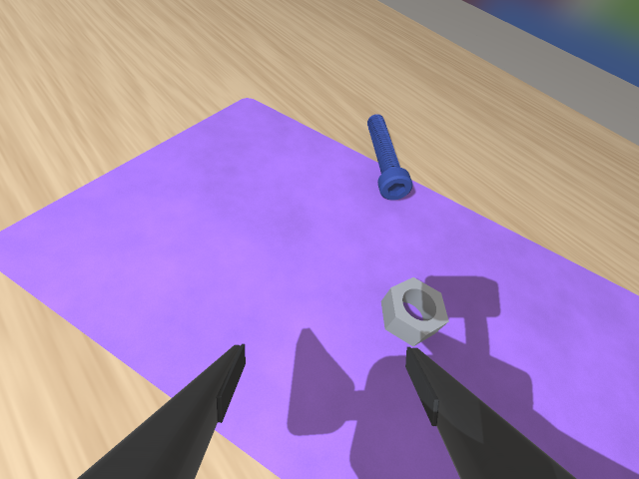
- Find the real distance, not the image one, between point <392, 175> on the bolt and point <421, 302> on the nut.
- Around 12 cm, point to point.
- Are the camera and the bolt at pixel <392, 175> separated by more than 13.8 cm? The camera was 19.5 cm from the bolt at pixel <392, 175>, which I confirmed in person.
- yes
